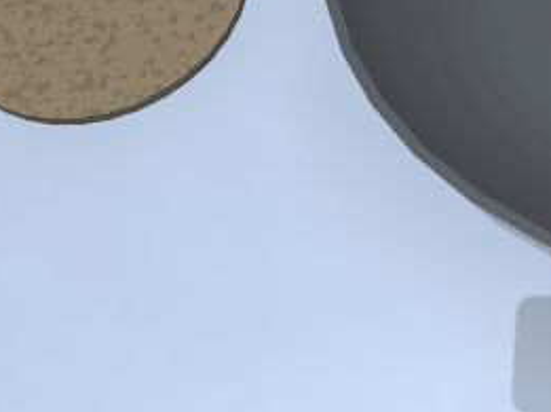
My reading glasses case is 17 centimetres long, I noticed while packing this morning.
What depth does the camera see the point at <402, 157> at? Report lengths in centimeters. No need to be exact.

Close to 25 centimetres.

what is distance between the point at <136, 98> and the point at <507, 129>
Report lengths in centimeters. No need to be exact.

Approximately 11 centimetres.

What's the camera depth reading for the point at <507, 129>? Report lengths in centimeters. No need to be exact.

Somewhere near 24 centimetres.

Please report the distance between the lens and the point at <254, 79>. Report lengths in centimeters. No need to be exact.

Its depth is about 26 centimetres.

